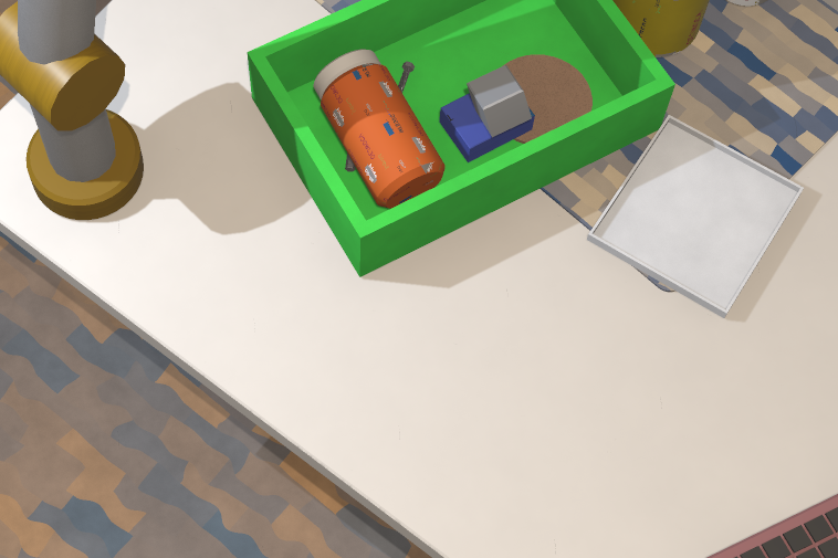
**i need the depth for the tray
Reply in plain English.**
It's roughly 4.5 ft from the lens.

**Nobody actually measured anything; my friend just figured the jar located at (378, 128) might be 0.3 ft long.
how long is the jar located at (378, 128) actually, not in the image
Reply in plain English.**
It comes to about 0.4 ft.

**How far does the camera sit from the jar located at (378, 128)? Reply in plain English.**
The depth is 4.3 ft.

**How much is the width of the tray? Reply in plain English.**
That'd be about 0.4 ft.

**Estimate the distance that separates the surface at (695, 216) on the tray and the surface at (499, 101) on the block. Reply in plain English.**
0.7 ft or so.

